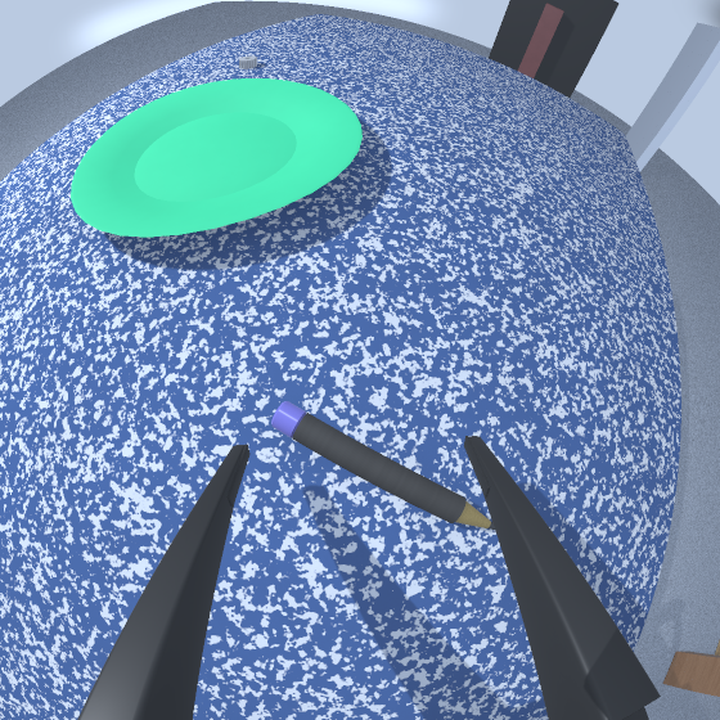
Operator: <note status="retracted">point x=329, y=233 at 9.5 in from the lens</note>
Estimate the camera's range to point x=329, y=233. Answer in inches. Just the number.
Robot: 8.4
